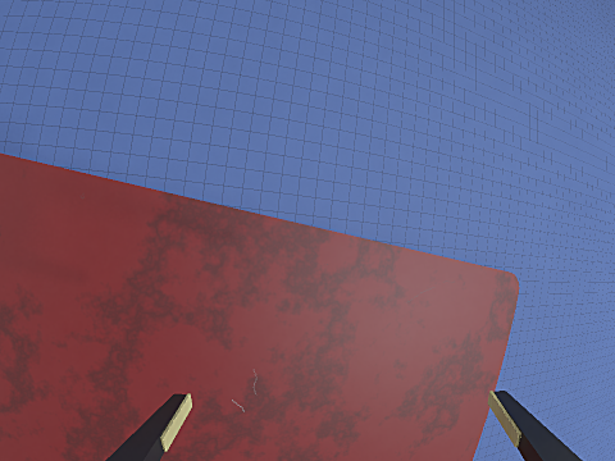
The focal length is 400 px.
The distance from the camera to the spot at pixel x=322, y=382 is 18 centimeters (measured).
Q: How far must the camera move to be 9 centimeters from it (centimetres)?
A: That would be 9 centimeters.
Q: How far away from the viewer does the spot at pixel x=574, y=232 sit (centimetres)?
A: The spot at pixel x=574, y=232 is at a depth of 24.3 centimeters.
